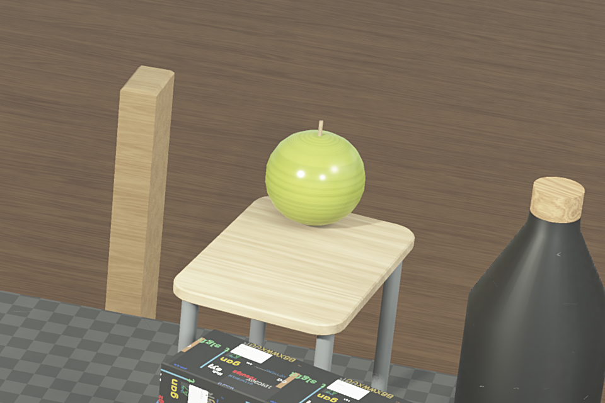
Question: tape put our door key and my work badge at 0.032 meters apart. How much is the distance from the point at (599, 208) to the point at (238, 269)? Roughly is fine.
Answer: Estimated: 2.4 meters.

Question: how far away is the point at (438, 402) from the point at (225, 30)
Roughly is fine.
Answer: Around 2.6 meters.

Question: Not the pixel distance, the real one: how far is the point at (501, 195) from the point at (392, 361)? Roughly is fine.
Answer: Estimated: 0.6 meters.

